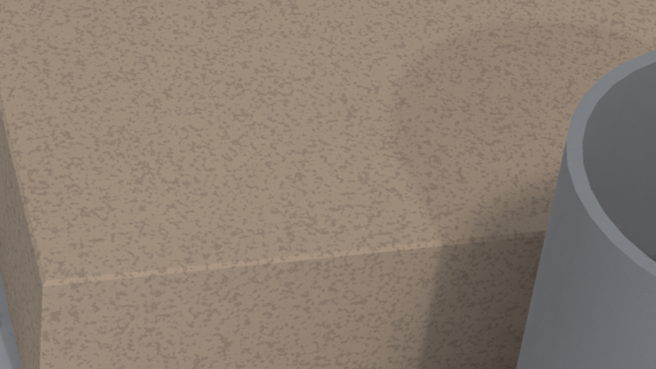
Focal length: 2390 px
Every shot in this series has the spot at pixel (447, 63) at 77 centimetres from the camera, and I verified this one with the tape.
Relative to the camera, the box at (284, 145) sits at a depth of 73 centimetres.
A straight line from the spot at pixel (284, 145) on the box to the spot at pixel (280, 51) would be 5 centimetres long.
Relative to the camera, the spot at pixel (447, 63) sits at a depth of 77 centimetres.
